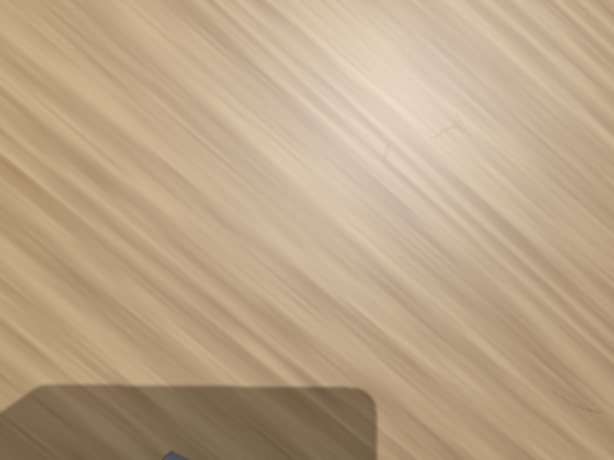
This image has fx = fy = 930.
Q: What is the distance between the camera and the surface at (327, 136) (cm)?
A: 18.1
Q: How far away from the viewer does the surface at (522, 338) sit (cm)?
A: 17.9
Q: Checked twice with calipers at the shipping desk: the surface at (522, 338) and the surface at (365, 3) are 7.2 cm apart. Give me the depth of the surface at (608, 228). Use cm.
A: 18
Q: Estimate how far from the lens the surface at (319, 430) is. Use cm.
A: 17.8
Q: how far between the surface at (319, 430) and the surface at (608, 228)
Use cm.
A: 6.9
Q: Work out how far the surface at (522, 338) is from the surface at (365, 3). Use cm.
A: 7.2
